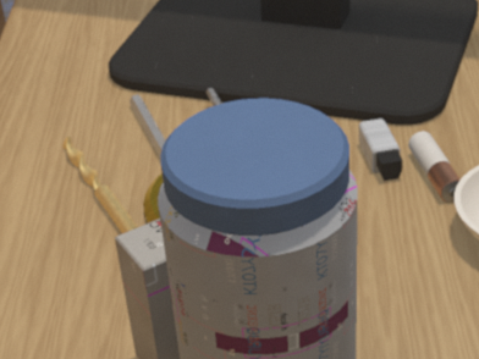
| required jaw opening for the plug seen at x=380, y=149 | 0.7 inches. |
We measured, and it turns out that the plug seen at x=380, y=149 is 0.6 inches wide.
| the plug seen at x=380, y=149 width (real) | 0.6 inches. |
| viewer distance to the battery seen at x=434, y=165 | 19 inches. |
